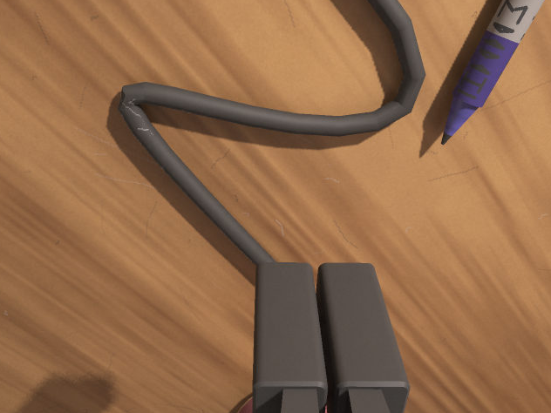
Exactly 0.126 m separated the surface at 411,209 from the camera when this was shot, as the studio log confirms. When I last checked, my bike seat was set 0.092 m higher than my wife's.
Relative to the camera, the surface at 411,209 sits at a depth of 0.126 m.
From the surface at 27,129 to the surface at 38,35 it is 0.022 m.
